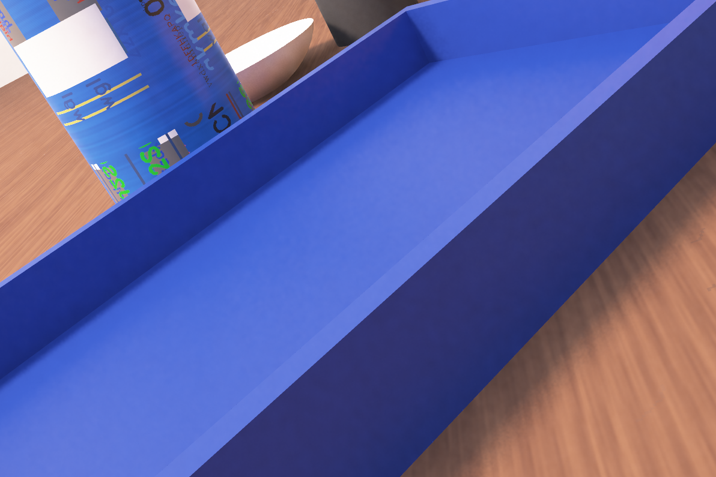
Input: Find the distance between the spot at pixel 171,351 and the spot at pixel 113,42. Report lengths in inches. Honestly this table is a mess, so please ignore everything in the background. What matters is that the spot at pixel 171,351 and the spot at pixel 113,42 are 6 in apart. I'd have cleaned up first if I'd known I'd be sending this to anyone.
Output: 6
